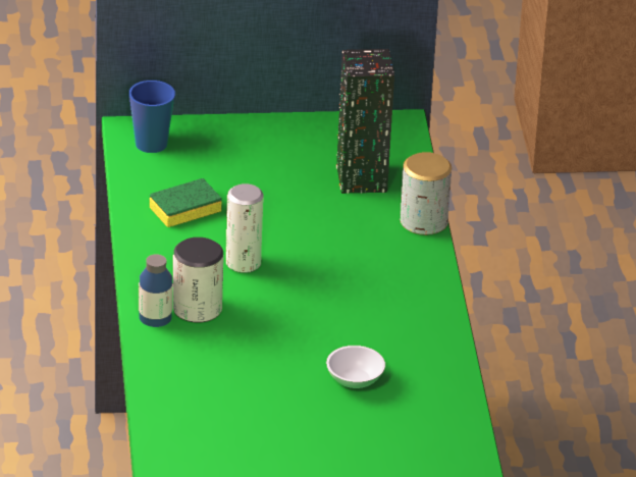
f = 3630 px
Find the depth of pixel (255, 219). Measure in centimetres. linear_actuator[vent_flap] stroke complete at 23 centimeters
545
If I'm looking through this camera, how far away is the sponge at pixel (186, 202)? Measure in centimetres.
560
